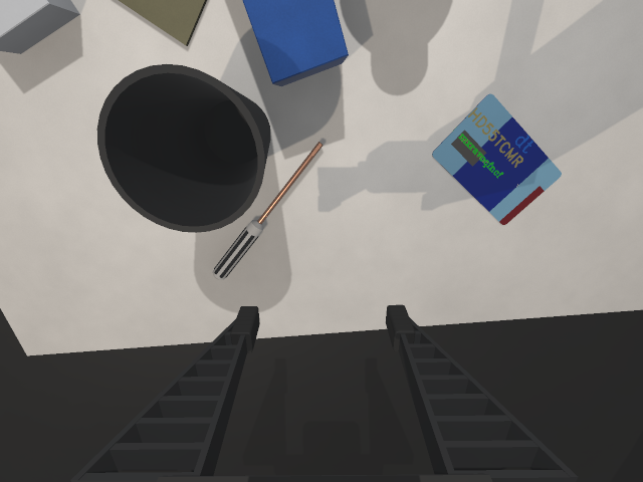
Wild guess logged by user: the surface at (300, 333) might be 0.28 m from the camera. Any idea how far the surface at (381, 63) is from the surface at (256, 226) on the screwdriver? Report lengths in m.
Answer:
roughly 0.14 m
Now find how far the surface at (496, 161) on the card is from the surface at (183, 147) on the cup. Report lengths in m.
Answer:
roughly 0.214 m
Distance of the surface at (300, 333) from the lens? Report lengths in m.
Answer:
roughly 0.302 m
